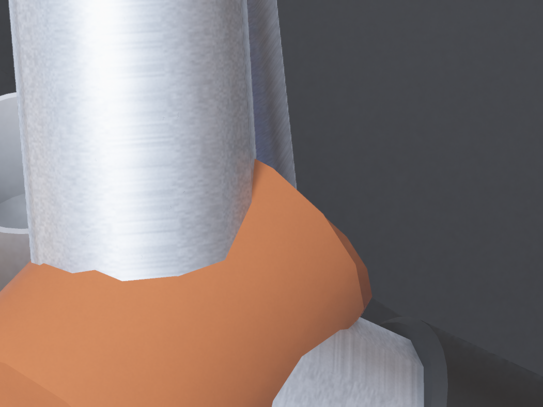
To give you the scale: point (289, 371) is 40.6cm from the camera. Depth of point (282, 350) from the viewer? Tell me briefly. The depth is 40cm.
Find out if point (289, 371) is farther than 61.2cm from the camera no
